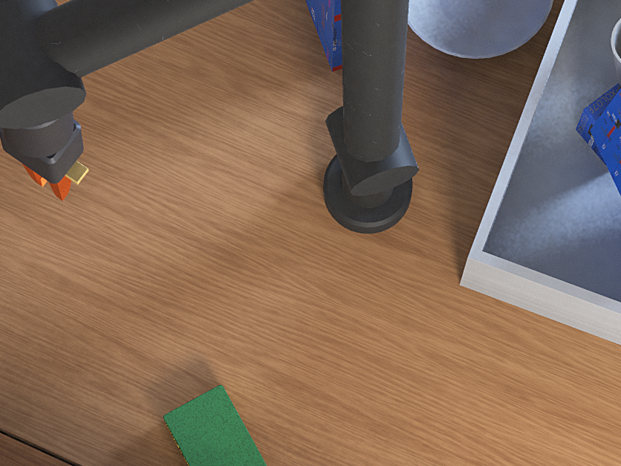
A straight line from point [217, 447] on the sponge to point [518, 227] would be 0.41 m long.
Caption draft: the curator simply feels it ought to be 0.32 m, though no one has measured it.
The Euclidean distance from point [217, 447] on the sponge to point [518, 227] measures 0.41 m.
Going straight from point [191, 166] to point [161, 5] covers 0.76 m.
